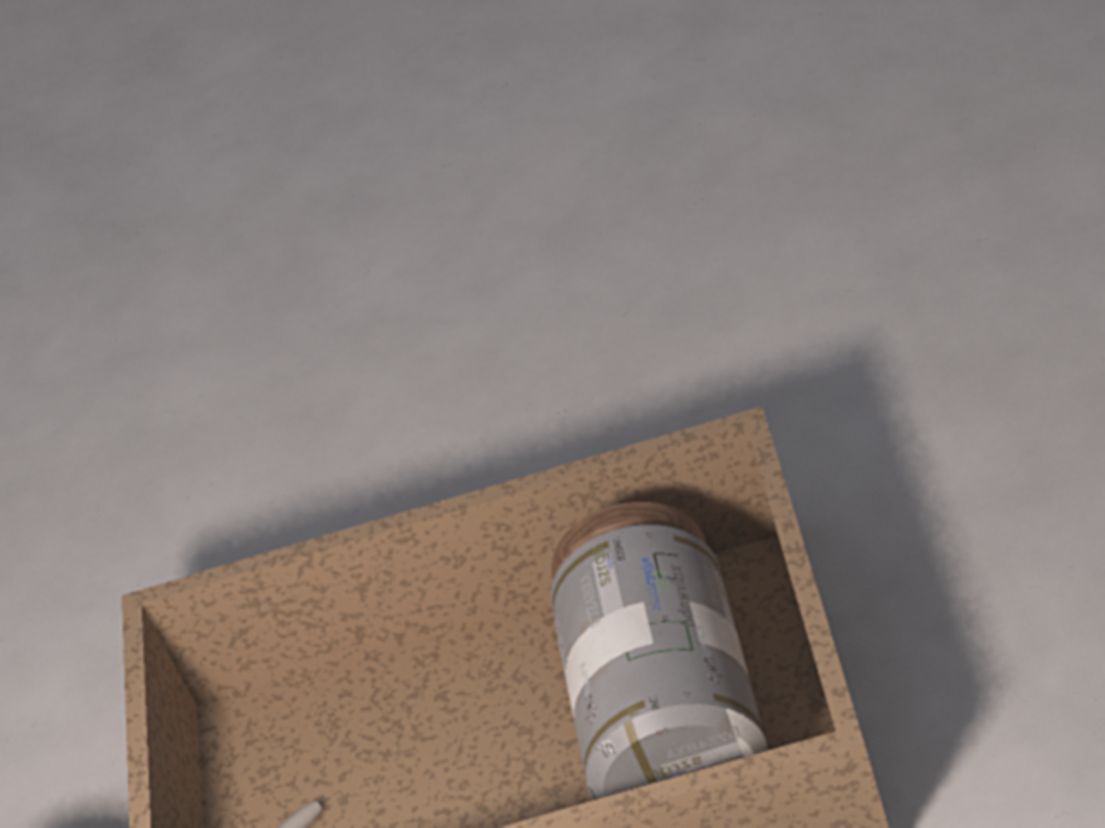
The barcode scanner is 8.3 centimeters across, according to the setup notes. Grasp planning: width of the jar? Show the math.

Distance from the camera: about 115.2 cm
Edges: (563, 663), (732, 618)
Size in pixels = sqrt((732 - 563)^2 + (663 - 618)^2) = 175 px
Focal length: about 2730 px
Real size = distance from the camera * size in pixels / focal length = 115.2 * 175 / 2730 = 7.4 cm
